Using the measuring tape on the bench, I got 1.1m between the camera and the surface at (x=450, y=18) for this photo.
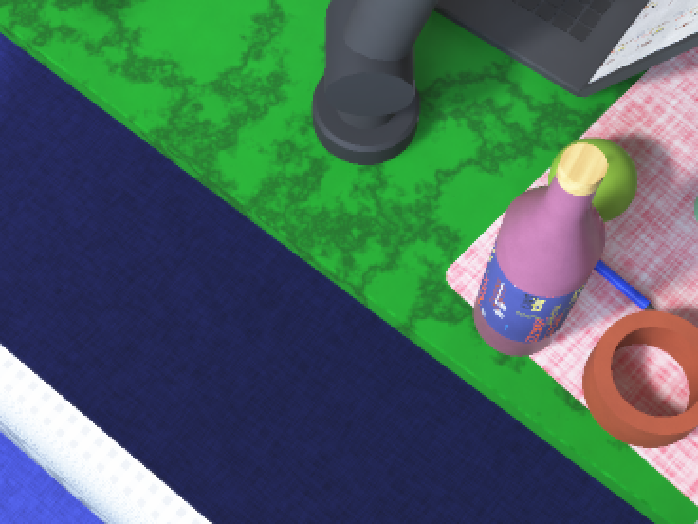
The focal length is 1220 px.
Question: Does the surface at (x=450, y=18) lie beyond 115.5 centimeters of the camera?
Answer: No.

